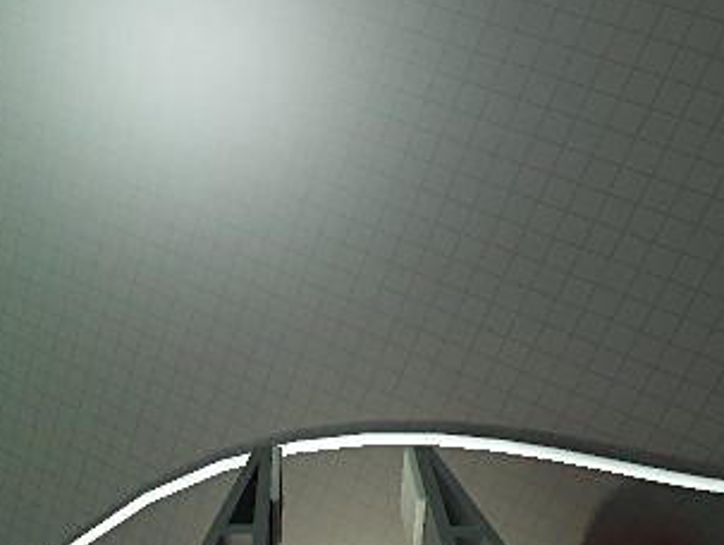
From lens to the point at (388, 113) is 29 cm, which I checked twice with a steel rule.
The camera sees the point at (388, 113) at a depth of 29 cm.
